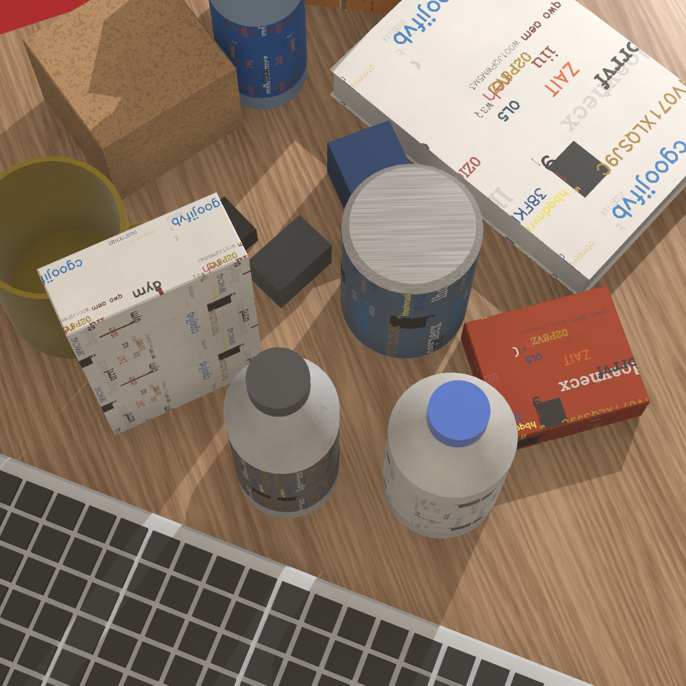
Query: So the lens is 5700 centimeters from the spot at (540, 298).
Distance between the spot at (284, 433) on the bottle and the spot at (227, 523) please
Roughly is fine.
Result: about 14 centimeters
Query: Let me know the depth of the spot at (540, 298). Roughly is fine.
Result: 5700 centimeters can't be right. It looks like about 89 centimeters.
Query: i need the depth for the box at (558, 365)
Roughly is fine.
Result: about 85 centimeters
